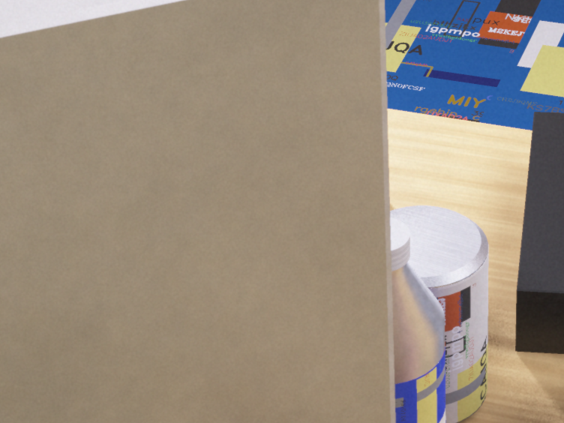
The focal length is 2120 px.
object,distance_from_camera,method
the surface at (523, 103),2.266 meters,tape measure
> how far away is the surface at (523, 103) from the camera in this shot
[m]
2.266 meters
